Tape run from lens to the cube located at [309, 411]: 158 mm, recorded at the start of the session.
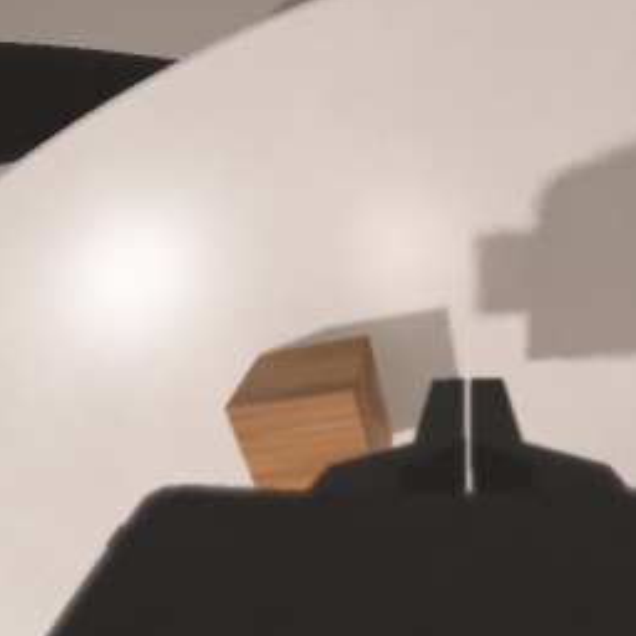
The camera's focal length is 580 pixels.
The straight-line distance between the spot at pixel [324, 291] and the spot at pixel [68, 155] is 102 mm.
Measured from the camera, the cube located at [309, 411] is 158 mm away.
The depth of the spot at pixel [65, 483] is 239 mm.
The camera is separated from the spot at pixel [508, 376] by 184 mm.
